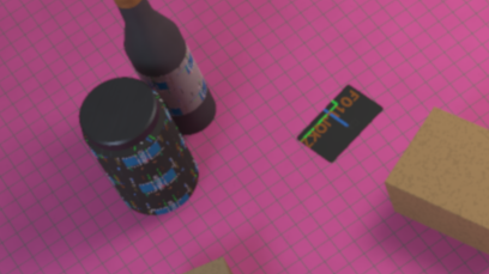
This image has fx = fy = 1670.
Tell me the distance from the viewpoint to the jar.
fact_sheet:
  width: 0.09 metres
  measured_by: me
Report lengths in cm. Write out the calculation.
True span ~ 9.0 cm (from the question)
Edge pixels: (103, 169), (173, 123)
Span in the image = sqrt((173 - 103)**2 + (169 - 123)**2) = 84 px
Depth = focal length * true span / span in the image = 1670 * 9.0 / 84 = 178.9 cm
